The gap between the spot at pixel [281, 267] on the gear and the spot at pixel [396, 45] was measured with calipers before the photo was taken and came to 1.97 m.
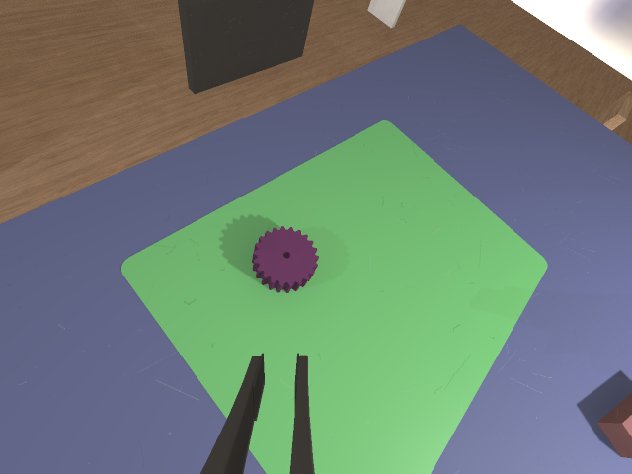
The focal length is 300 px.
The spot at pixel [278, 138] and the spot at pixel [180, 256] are 0.13 m apart.
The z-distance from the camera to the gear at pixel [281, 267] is 0.18 m.
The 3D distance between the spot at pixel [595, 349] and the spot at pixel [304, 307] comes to 0.23 m.
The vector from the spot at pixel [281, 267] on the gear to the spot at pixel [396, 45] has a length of 1.97 m.
